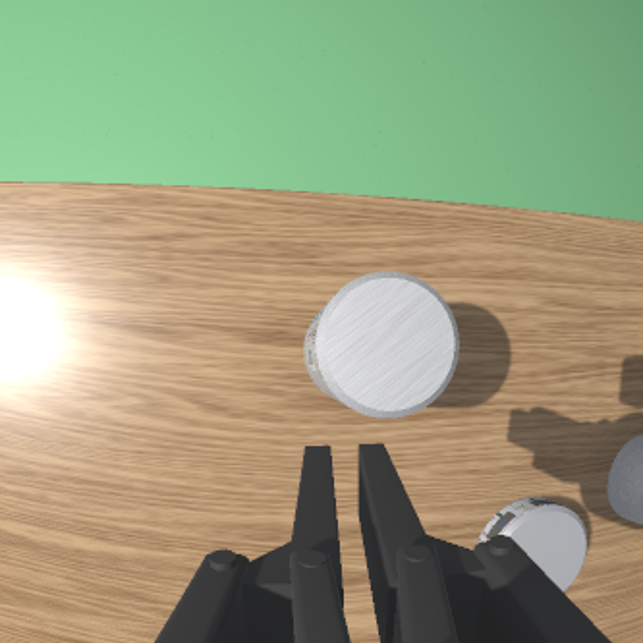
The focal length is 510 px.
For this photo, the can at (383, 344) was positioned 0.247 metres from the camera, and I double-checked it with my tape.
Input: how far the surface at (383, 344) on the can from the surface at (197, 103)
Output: I get 1.092 metres.
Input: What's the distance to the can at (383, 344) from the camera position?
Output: That's 0.247 metres.
